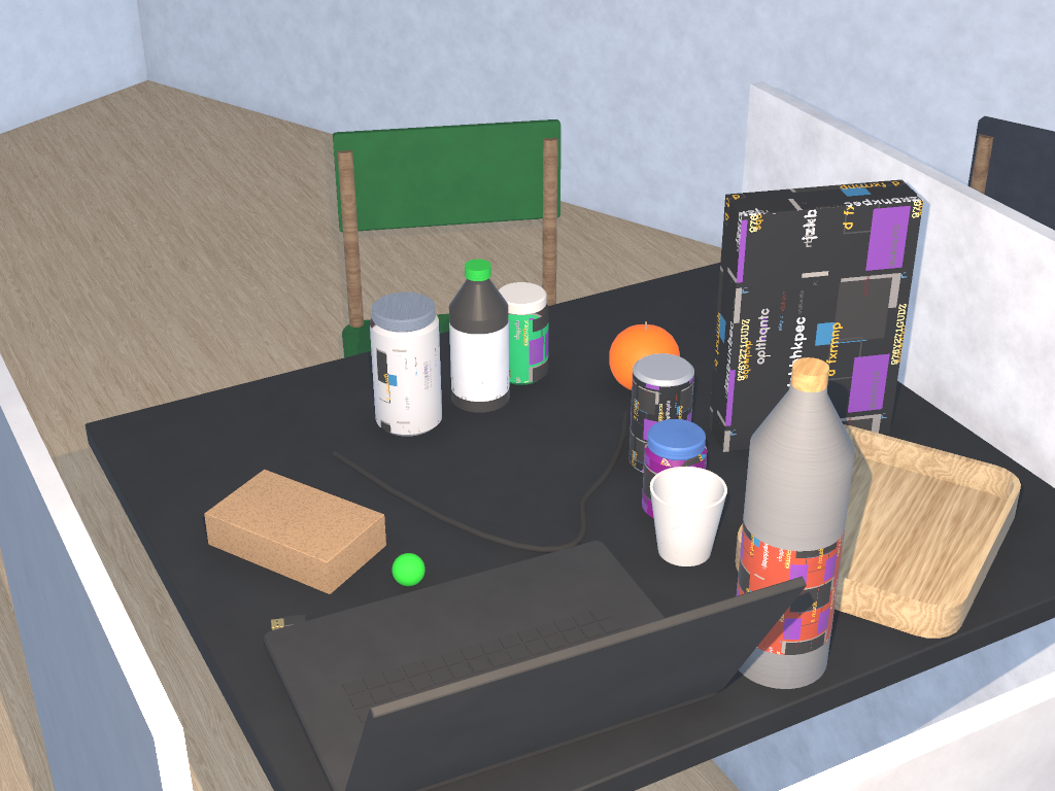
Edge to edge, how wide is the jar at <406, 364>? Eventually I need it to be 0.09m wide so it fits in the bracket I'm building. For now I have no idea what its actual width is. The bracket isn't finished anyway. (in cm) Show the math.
Distance ≈ 169.6 cm
Endpoints: (372, 365), (439, 362)
Span in the image = √((439 - 372)² + (365 - 362)²) = 67 px
Focal length ≈ 1520 px
Physical span = distance · span in the image / focal length = 169.6 · 67 / 1520 = 7.5 cm
